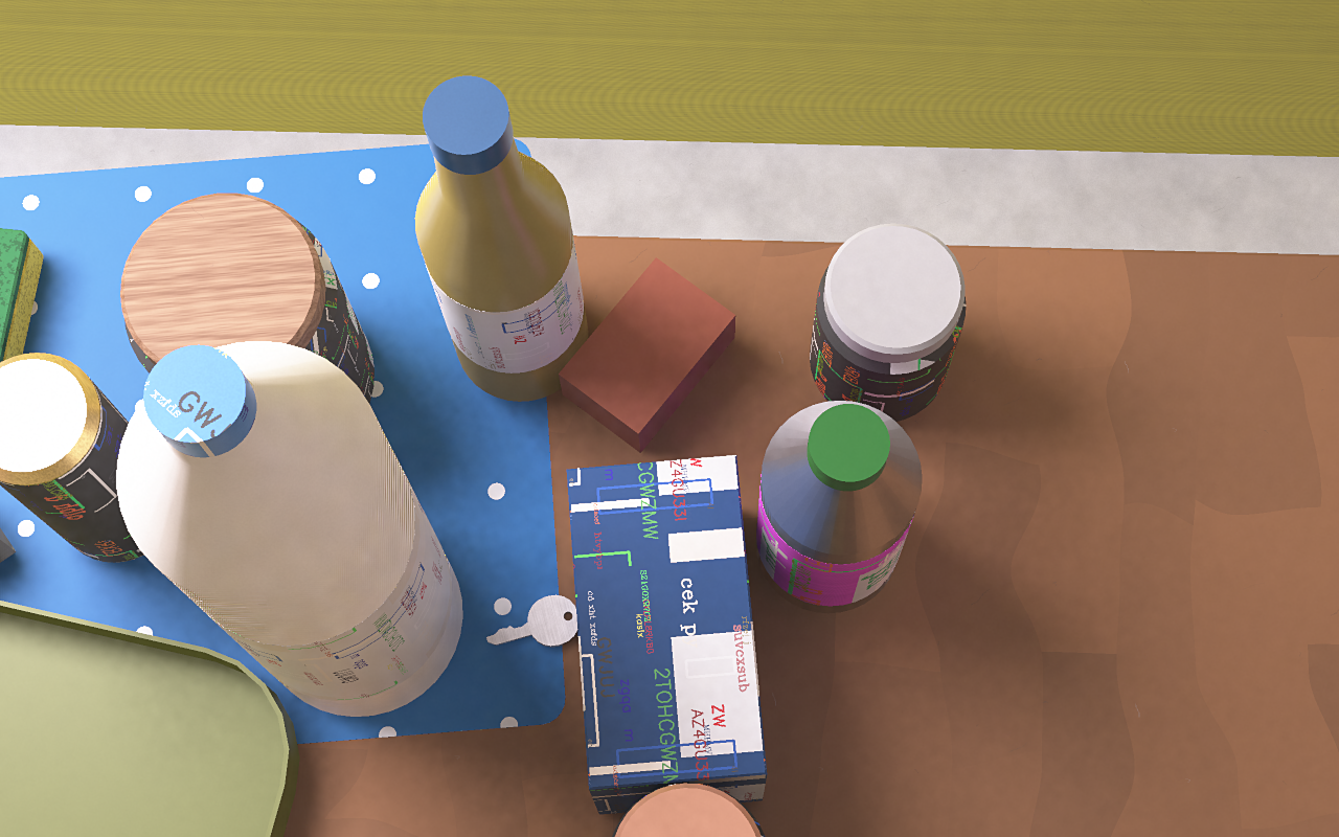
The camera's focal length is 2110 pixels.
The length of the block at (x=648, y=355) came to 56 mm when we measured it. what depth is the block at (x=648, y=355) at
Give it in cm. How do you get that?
True size ≈ 5.6 cm (as stated)
Opposite edges: (595, 418), (700, 289)
Size in pixels = √((700 − 595)² + (418 − 289)²) = 166 px
Distance from the camera = focal length × true size / size in pixels = 2110 × 5.6 / 166 = 71.2 cm
